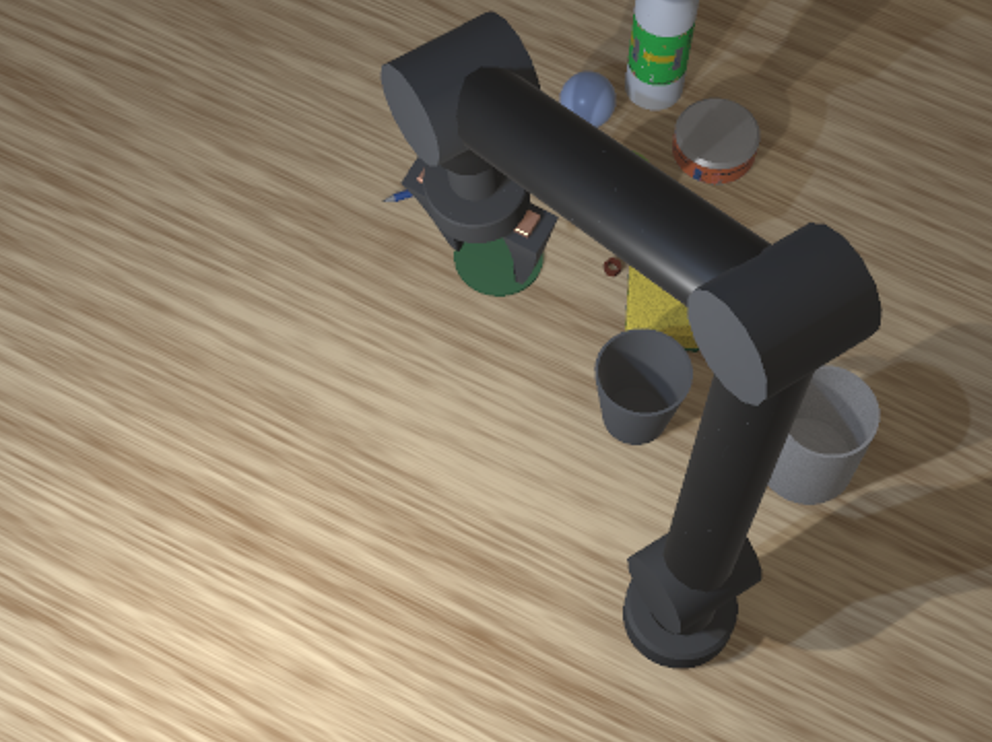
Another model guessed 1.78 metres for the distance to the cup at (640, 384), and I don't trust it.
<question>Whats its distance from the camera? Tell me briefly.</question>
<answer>1.49 metres.</answer>
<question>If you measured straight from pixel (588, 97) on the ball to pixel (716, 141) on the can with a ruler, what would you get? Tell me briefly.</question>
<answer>Roughly 0.13 metres.</answer>
